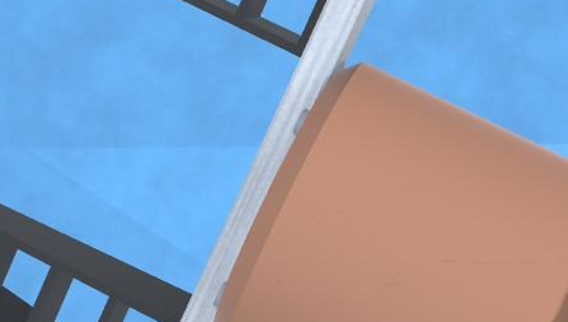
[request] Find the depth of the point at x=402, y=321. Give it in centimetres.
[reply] 20.3 cm
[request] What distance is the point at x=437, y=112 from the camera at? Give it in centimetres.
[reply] 21.8 cm
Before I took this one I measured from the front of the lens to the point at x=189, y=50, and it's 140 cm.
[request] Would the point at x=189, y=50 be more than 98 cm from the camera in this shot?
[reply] Yes
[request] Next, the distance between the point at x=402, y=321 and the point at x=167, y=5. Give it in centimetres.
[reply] 121.3 cm
